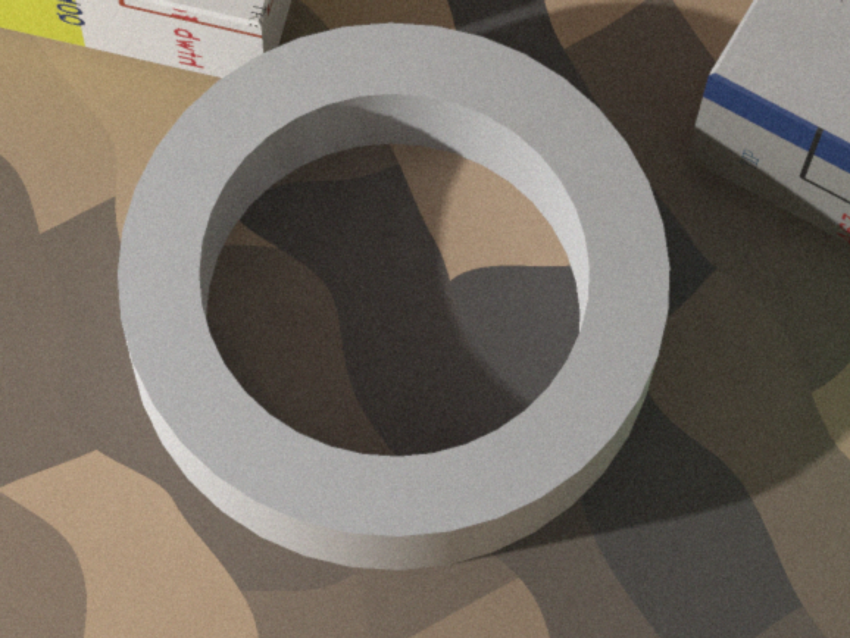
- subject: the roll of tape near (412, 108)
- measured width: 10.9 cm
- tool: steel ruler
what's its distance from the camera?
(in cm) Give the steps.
Physical size ≈ 10.9 cm, as given
Edge pixels: (119, 296), (668, 296)
Size in the image = 668 - 119 = 549 px
Focal length ≈ 2670 px
Distance = focal length · physical size / size in the image = 2670 · 10.9 / 549 = 53.0 cm
